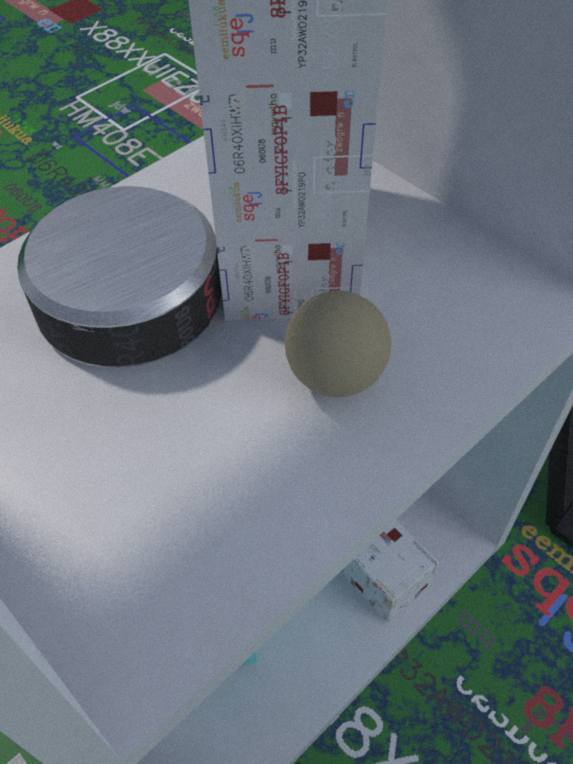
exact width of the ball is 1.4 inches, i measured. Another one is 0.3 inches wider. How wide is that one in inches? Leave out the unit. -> 1.7
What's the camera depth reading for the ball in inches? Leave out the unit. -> 9.8
